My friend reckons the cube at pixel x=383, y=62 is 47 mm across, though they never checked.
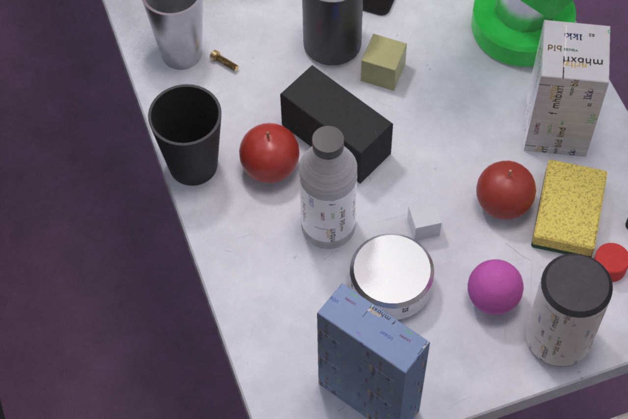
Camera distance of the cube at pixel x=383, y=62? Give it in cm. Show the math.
Actual span ≈ 4.7 cm
Endpoints: (363, 56), (403, 68)
Apparent span = √((403 − 363)² + (68 − 56)²) = 42 px
Focal length ≈ 1340 px
Distance = focal length × actual span / apparent span = 1340 × 4.7 / 42 = 150.0 cm
